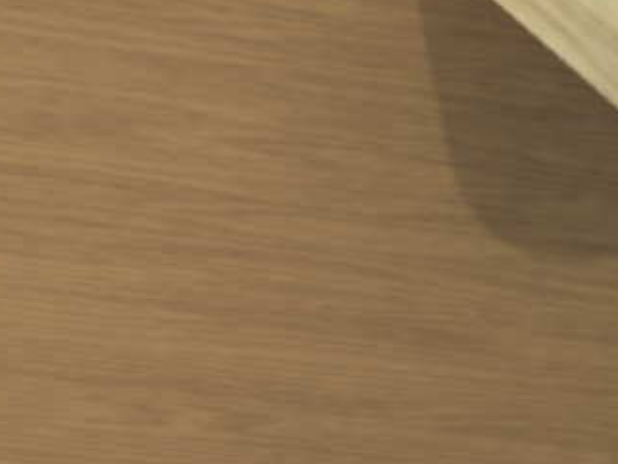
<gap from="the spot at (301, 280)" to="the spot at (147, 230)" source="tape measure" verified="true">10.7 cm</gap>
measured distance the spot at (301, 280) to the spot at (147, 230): 10.7 cm
